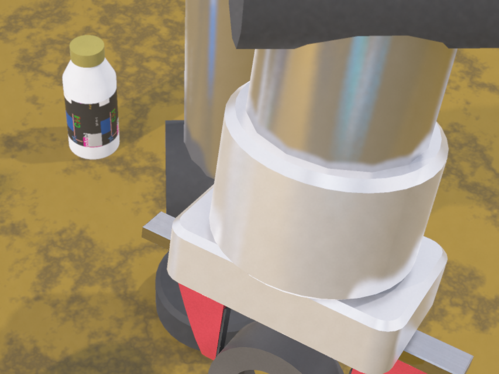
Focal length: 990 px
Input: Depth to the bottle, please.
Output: 87.7 cm.
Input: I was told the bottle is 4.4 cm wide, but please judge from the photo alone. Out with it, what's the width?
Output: 4.6 cm.
